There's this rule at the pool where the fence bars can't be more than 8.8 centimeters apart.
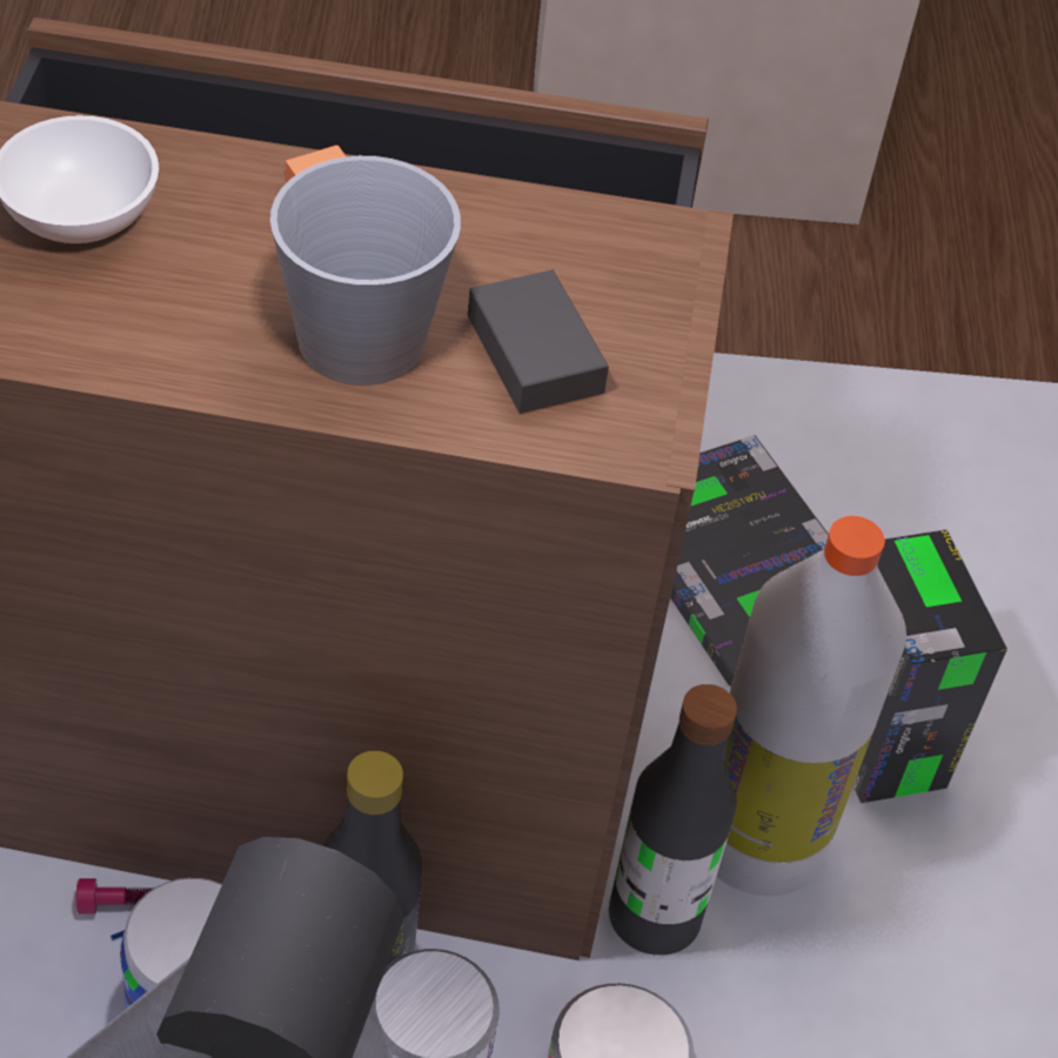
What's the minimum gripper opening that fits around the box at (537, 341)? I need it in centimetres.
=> 4.9 centimeters
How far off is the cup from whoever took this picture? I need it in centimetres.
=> 104.8 centimeters
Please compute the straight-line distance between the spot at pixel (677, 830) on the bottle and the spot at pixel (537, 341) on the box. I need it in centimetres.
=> 35.2 centimeters
